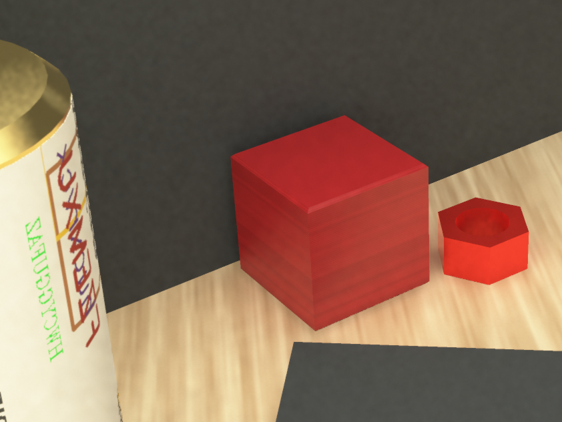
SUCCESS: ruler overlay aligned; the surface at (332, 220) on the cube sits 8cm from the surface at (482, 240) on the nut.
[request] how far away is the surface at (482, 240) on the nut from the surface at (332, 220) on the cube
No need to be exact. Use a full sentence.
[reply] A straight line from the surface at (332, 220) on the cube to the surface at (482, 240) on the nut would be 8cm long.
